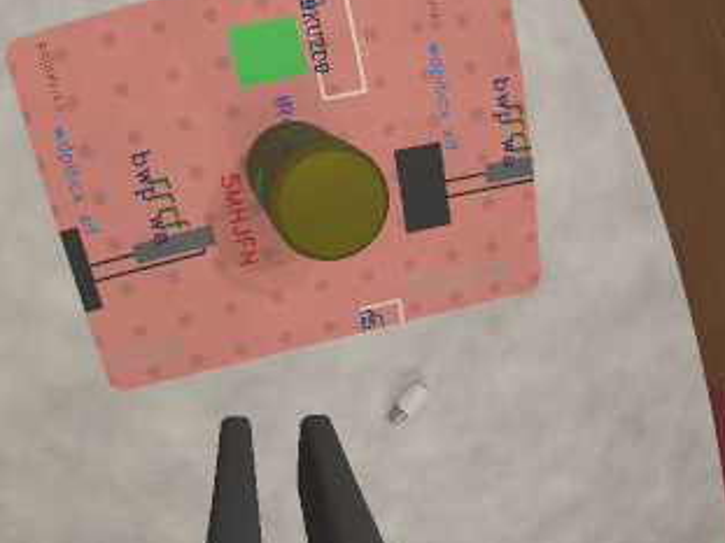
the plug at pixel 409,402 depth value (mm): 553
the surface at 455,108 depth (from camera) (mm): 504
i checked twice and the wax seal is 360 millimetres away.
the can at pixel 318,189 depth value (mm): 369
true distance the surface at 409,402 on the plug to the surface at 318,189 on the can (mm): 242
